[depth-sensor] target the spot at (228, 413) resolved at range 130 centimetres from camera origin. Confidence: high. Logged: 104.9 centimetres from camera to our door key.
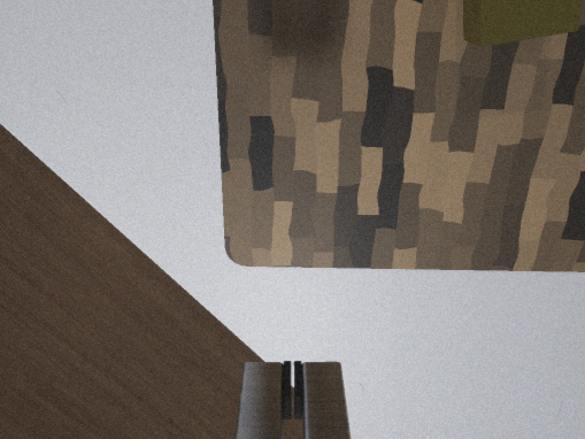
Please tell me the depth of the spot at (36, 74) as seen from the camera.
~22.1 centimetres.
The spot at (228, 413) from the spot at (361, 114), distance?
~121.7 centimetres.
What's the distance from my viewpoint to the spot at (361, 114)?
~22.7 centimetres.
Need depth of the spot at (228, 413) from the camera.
130 centimetres.
